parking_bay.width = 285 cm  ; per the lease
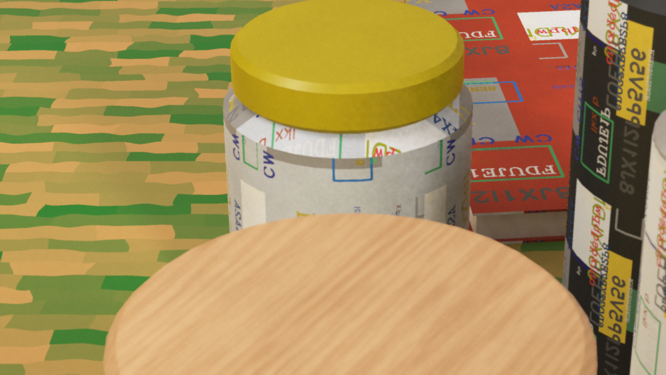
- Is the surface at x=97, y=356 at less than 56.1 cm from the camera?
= Yes.
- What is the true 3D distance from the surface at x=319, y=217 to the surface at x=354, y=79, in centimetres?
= 15.2
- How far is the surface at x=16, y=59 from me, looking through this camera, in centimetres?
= 68.4
